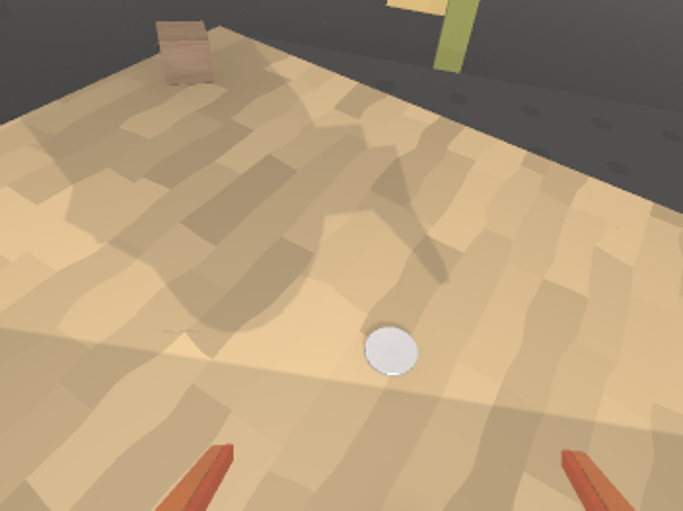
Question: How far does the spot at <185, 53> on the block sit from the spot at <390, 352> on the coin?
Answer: 20.3 cm.

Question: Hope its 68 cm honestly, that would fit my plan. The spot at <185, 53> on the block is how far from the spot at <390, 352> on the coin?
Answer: 20.3 cm.

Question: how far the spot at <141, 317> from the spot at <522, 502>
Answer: 14.2 cm.

